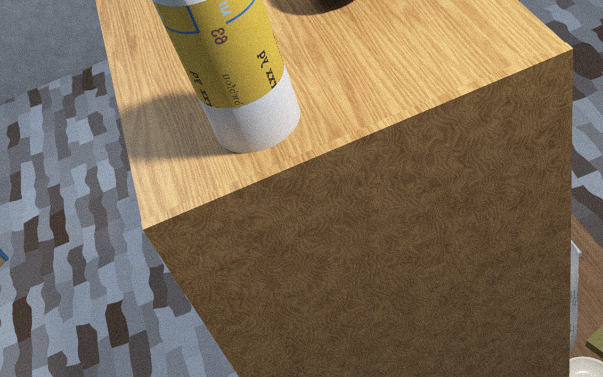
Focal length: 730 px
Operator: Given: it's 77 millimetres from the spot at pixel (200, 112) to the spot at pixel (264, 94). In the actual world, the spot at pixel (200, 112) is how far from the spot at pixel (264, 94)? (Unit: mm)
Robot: Straight line: 77 millimetres.
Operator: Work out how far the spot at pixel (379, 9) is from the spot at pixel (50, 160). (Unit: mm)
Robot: I get 2556 millimetres.
